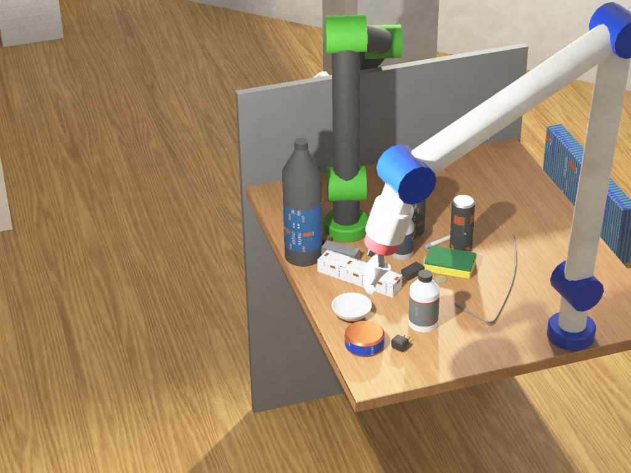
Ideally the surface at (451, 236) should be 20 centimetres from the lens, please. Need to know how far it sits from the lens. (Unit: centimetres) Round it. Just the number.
320
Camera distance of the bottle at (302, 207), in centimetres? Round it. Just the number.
309
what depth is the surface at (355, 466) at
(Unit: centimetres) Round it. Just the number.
372
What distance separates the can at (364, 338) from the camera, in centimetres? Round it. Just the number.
292
